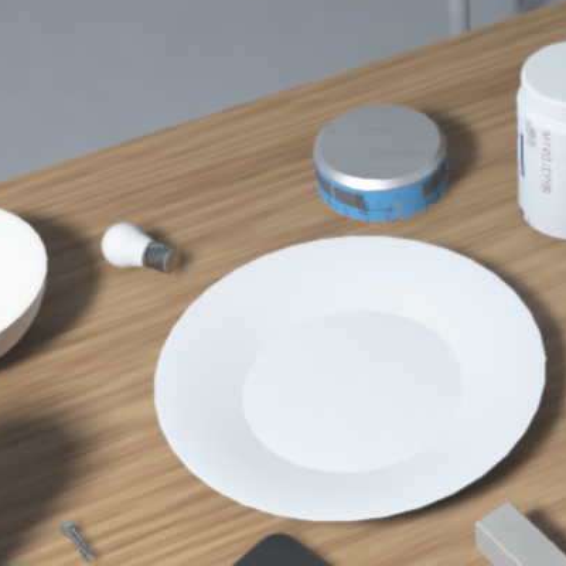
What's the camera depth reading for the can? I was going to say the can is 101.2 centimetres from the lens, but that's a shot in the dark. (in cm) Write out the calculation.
Real size ≈ 8.3 cm
Edge pixels: (314, 163), (446, 163)
Apparent size = 446 − 314 = 132 px
Focal length ≈ 1770 px
Depth = focal length × real size / apparent size = 1770 × 8.3 / 132 = 111.3 cm
